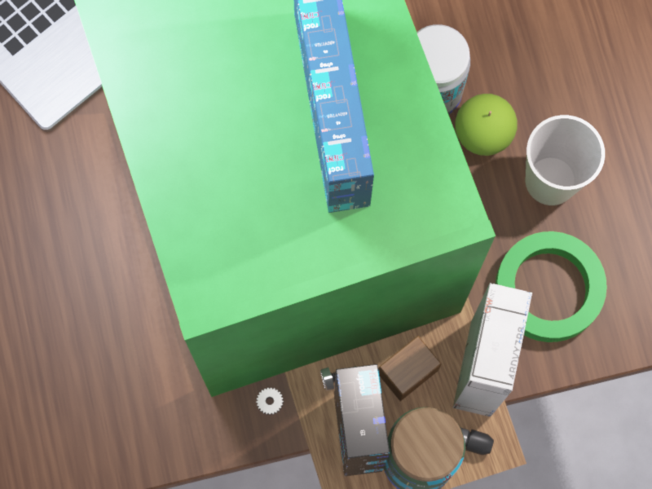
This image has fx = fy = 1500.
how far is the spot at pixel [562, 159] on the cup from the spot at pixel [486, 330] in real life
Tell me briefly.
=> Approximately 0.29 m.
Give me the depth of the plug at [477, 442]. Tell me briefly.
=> 1.48 m, roughly.
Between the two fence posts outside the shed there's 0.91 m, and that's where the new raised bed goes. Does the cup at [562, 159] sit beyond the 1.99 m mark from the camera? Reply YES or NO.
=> NO
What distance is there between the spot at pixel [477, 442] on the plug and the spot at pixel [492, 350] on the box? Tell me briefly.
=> Around 0.17 m, point to point.
